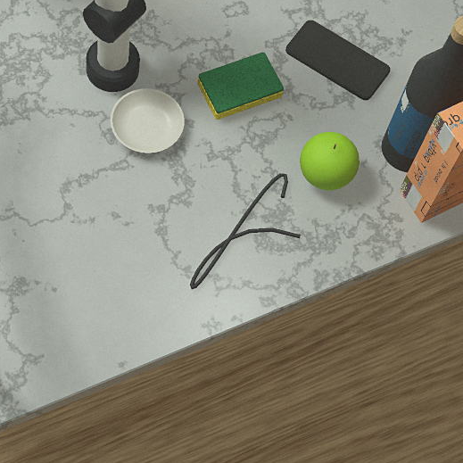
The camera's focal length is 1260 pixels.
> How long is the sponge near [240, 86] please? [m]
It's 0.11 m long.
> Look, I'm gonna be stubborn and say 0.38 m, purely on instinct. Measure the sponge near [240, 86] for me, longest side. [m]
Maybe 0.11 m.
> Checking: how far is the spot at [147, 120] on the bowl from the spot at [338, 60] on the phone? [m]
Approximately 0.29 m.
